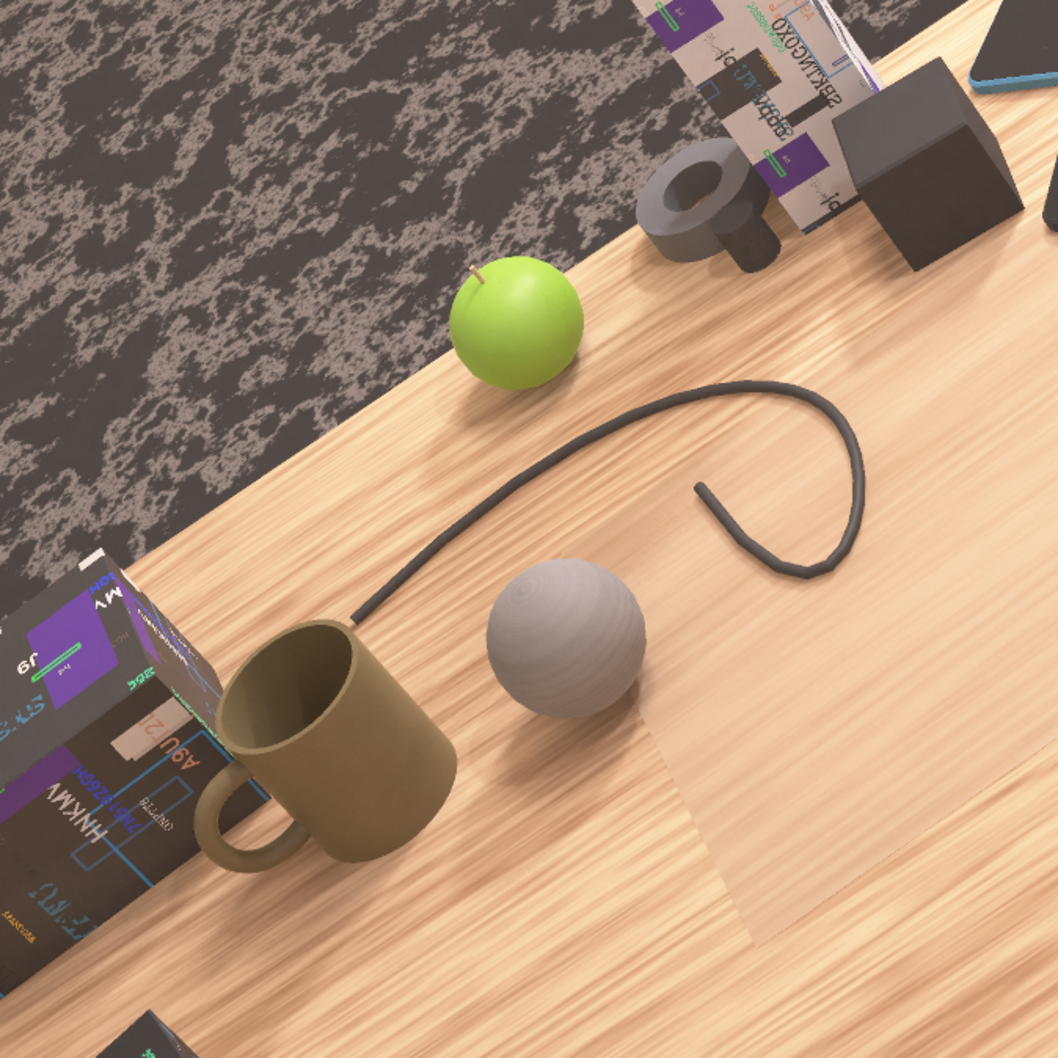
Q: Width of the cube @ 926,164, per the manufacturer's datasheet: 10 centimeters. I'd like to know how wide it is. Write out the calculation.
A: Physical span = 10.0 cm (your figure)
There's nothing to calculate: the width is 10.0 cm.
